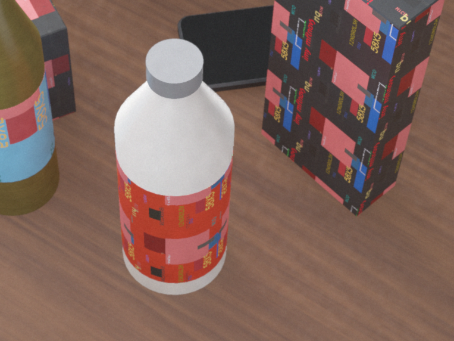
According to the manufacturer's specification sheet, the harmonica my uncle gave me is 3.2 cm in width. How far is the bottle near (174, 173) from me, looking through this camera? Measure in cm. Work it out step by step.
Actual span ≈ 6.5 cm
Edge pixels: (116, 166), (231, 166)
Span in the image = 231 − 116 = 115 px
Focal length ≈ 1240 px
Depth = focal length × actual span ÷ span in the image = 1240 × 6.5 ÷ 115 = 70.1 cm
